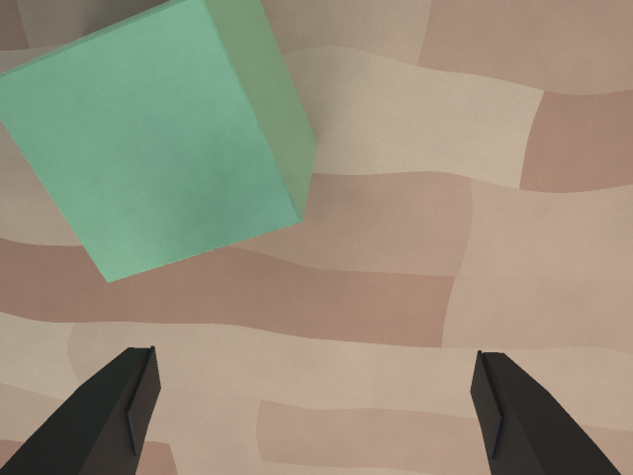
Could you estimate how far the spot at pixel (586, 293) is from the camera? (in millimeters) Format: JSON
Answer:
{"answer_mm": 175}
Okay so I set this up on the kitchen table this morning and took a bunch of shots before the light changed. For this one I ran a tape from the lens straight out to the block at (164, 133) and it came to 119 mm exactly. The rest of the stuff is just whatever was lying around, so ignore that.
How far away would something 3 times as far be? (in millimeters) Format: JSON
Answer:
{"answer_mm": 357}
